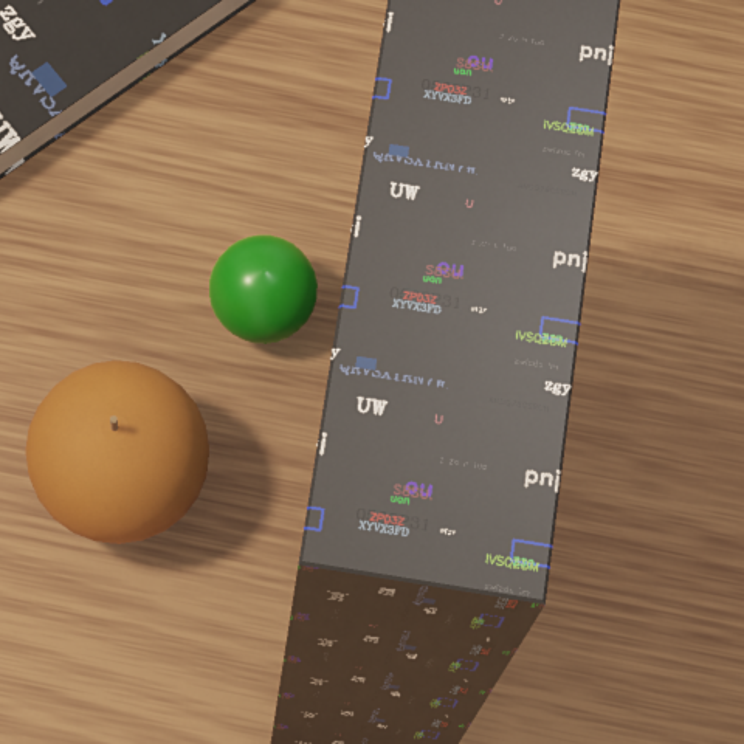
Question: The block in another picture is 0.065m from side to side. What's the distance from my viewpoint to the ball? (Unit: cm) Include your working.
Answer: True span ≈ 3.9 cm
Edges: (224, 327), (300, 251)
Span in the image = √((300 − 224)² + (327 − 251)²) = 107 px
Focal length ≈ 2380 px
Distance from the camera = focal length × true span ÷ span in the image = 2380 × 3.9 ÷ 107 = 86.7 cm
